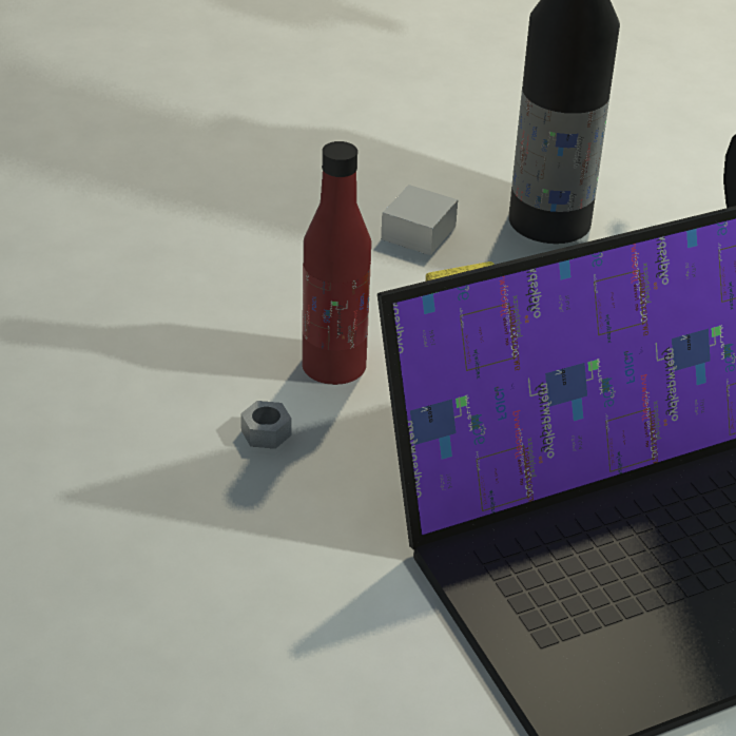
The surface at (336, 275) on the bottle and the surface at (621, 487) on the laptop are 0.3 m apart.
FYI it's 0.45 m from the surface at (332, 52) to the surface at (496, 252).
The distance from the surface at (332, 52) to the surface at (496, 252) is 0.45 m.
